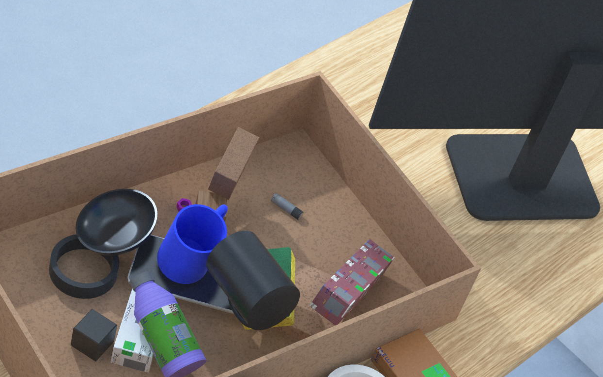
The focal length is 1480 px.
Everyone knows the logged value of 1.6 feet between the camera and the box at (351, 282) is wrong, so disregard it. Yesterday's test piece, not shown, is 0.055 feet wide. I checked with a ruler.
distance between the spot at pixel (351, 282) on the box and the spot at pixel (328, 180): 0.9 feet
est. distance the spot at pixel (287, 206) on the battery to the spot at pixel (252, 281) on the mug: 1 foot
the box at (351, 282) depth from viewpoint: 6.5 feet
